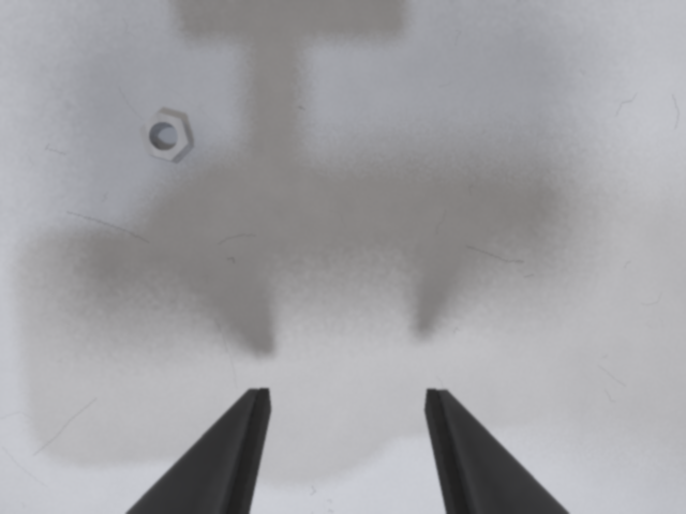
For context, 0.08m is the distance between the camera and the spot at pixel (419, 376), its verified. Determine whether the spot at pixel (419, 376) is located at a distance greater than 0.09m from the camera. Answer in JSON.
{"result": false}
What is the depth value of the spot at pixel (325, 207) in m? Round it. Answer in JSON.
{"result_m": 0.08}
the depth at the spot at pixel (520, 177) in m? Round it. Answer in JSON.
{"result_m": 0.08}
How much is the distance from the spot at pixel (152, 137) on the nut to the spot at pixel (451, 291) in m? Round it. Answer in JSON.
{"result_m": 0.06}
